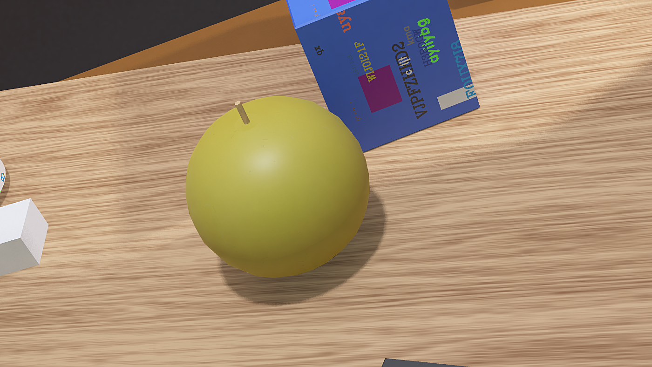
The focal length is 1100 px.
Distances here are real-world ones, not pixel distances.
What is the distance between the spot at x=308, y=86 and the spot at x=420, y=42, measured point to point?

10.3 cm

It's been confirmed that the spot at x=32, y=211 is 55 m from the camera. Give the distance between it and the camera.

About 54.9 cm, going by the photo. Is 55 m a typo?

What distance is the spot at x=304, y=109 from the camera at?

44.6 cm

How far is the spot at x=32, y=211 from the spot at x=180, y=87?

11.7 cm

